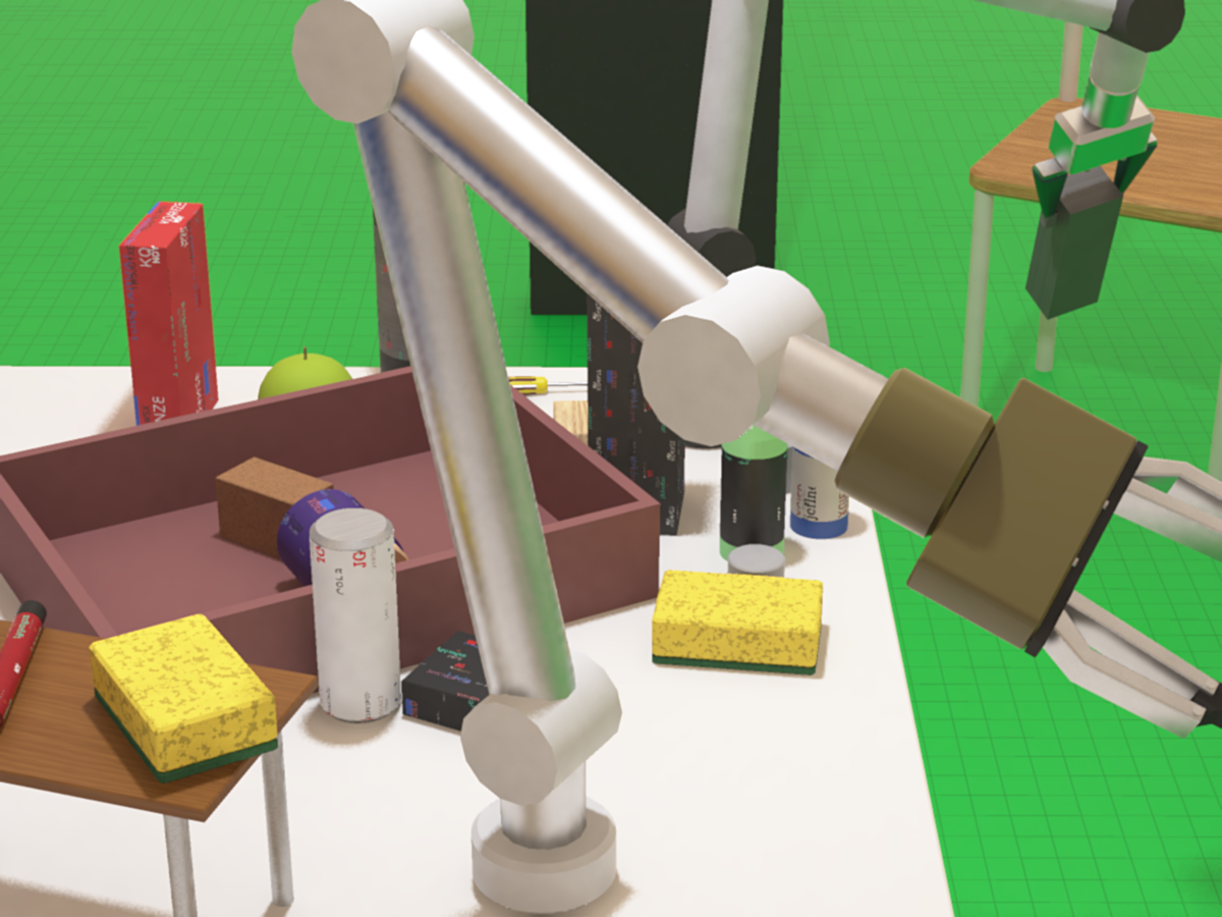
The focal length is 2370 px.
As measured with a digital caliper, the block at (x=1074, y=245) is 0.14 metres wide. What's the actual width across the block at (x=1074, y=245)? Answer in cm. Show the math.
True span = 14.0 cm (as stated)
Answer: 14.0 cm
